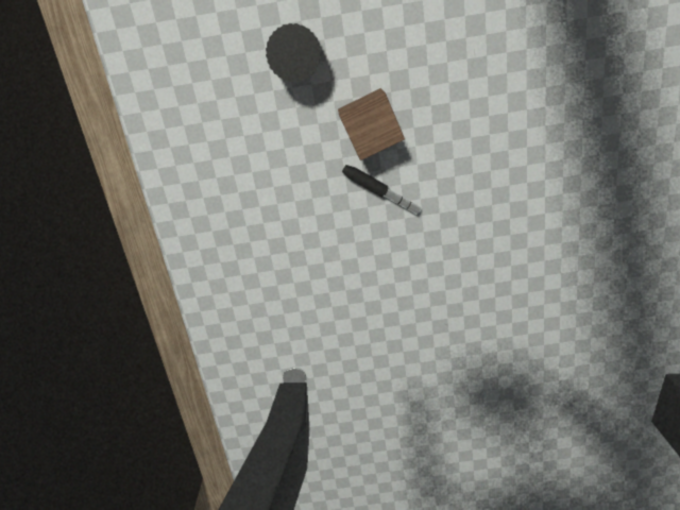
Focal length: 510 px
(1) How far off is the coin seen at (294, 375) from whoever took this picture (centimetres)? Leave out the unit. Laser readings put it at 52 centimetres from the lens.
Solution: 52
